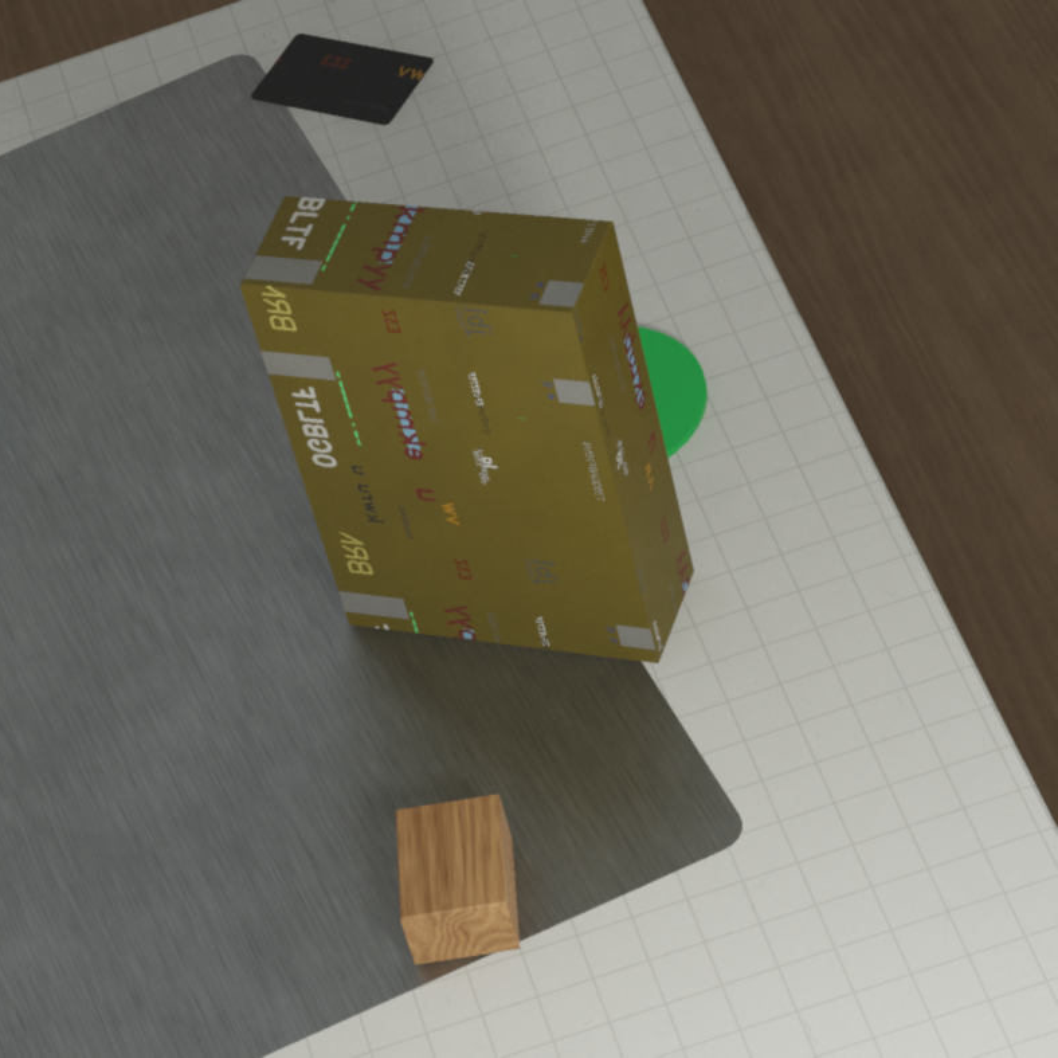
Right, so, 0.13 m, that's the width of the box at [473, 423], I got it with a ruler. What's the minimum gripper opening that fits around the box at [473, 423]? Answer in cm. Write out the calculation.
Real span = 13.0 cm (from the question)
No estimate is needed, so the answer is 13.0 cm.
